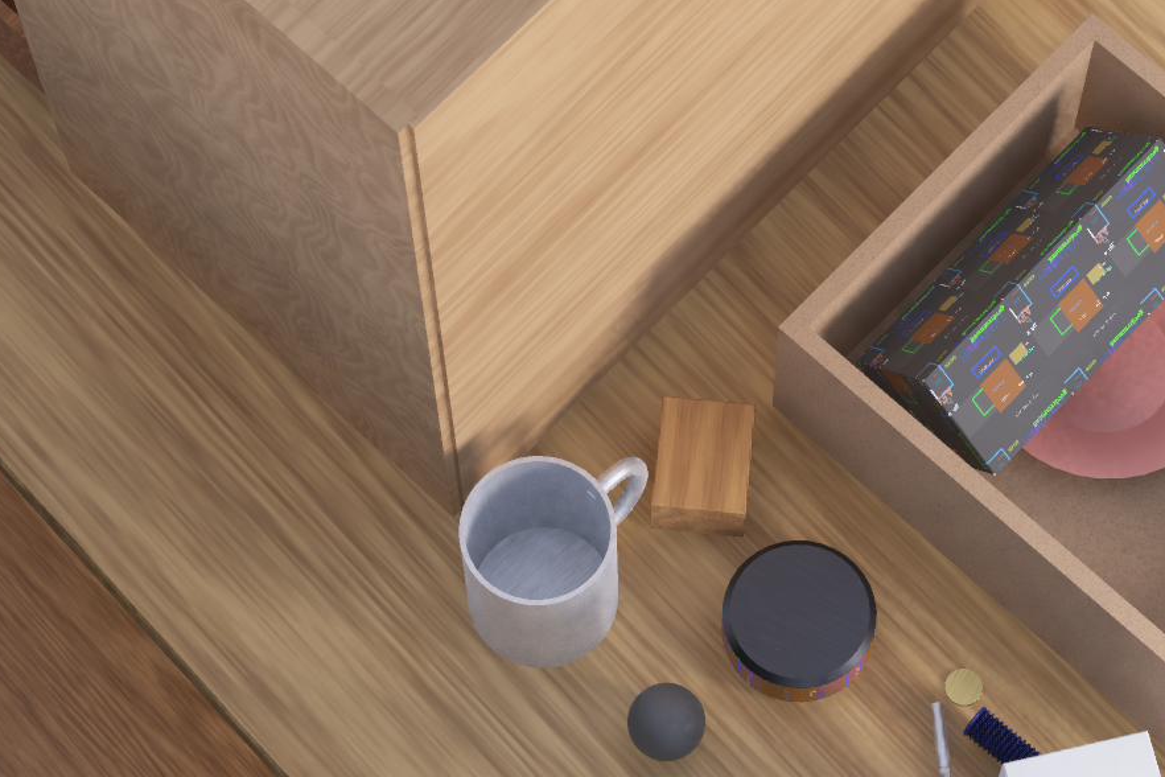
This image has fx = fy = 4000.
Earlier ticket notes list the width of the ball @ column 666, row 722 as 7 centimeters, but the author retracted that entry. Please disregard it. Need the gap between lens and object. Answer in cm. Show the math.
Real size ≈ 4.2 cm
Opposite edges: (628, 722), (704, 722)
Size in pixels = 704 - 628 = 76 px
Depth = focal length * real size / size in pixels = 4000 * 4.2 / 76 = 221.1 cm
